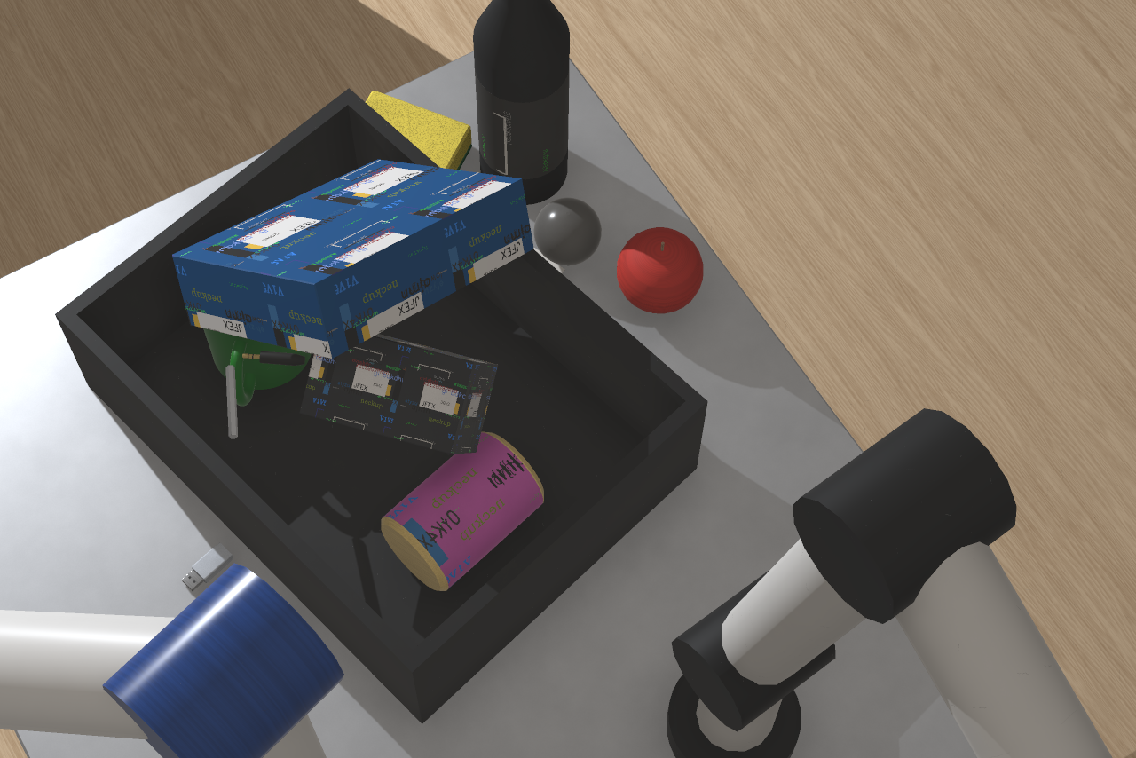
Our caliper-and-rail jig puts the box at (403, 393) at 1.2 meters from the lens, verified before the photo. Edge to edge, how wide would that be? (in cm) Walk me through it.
Distance from the camera = 120.0 cm (as stated)
Edges: (386, 436), (410, 342)
Size in pixels = sqrt((410 - 386)^2 + (436 - 342)^2) = 97 px
Focal length: about 1920 px
Actual size = distance from the camera * size in pixels / focal length = 120.0 * 97 / 1920 = 6.1 cm
